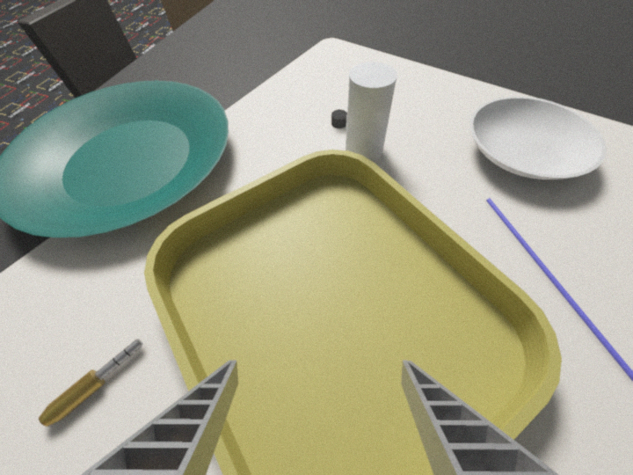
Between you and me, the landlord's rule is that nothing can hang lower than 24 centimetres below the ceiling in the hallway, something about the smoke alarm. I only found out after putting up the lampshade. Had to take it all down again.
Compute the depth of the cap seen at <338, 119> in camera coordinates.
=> 31.4 centimetres
